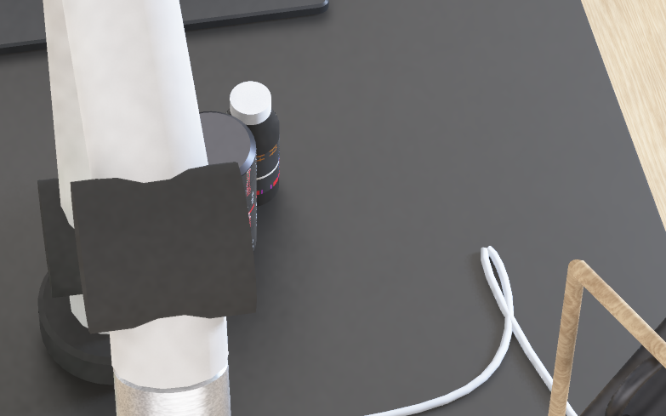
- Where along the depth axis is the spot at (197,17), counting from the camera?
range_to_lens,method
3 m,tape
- 3 m.
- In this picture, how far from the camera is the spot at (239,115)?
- ~2.81 m.
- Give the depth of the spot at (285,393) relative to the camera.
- ~2.79 m.
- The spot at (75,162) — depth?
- ~2.58 m.
